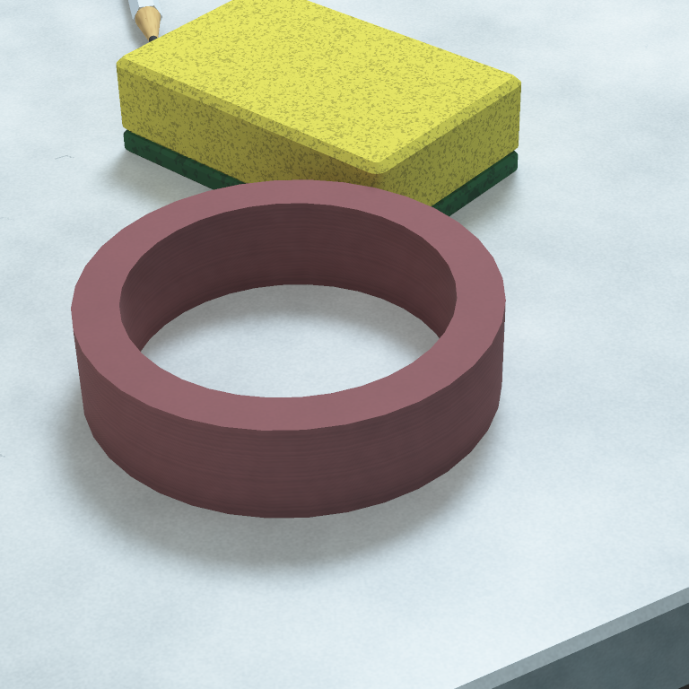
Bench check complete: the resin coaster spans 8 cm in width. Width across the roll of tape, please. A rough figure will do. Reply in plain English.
I'd say 9 cm.
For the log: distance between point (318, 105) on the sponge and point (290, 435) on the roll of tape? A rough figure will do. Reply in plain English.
That's roughly 13 cm.
